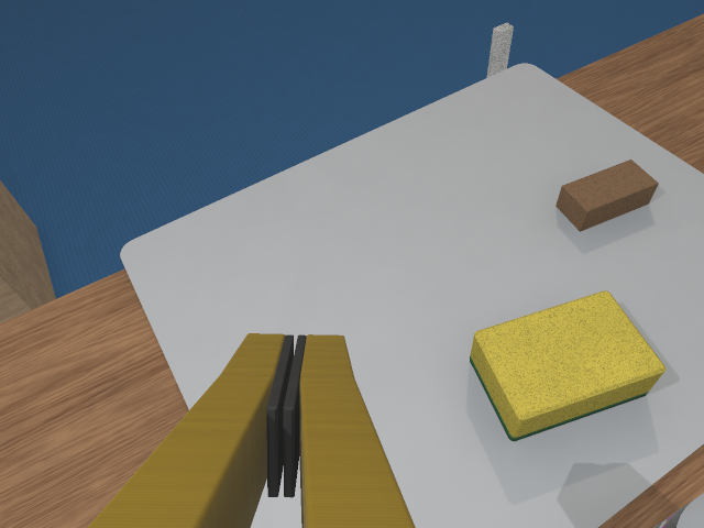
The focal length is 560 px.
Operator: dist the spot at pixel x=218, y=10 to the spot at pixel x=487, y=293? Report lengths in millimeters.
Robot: 2369 mm
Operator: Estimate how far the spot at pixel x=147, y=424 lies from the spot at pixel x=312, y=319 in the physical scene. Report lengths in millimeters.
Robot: 142 mm
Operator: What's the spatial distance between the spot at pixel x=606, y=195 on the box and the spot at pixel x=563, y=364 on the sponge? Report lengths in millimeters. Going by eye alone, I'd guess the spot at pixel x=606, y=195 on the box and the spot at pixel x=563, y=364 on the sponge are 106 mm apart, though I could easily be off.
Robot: 178 mm
